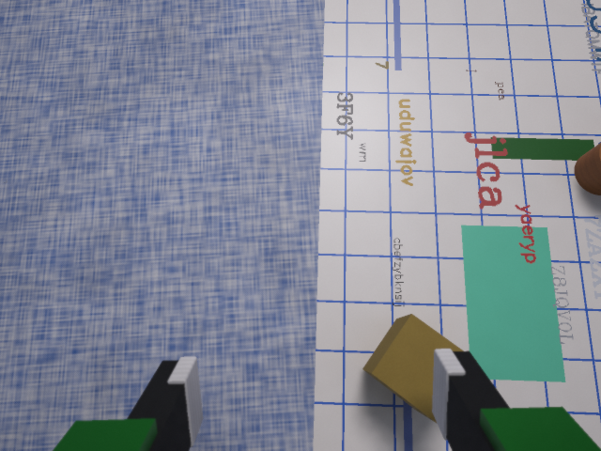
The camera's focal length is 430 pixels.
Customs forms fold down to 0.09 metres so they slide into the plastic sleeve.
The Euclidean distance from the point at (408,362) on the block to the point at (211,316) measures 0.11 metres.
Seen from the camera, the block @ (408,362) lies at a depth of 0.19 metres.
